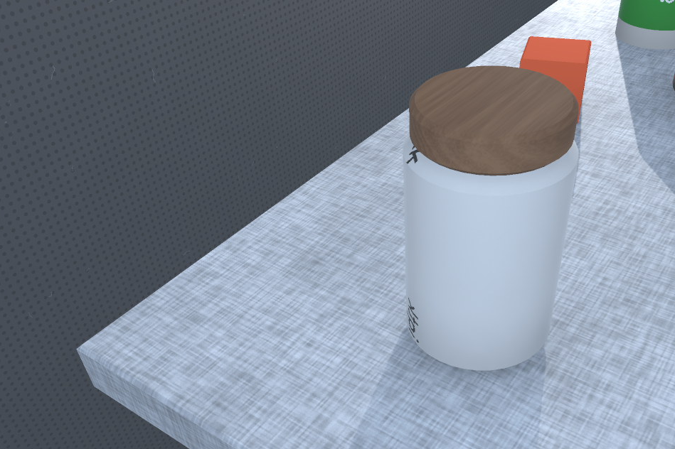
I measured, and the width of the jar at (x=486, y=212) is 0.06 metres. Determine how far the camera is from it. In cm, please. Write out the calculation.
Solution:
True size ~ 6.0 cm (given)
Opposite edges: (405, 218), (567, 218)
Apparent size = 567 - 405 = 162 px
Focal length ~ 680 px
Distance from the camera = focal length * true size / apparent size = 680 * 6.0 / 162 = 25.2 cm
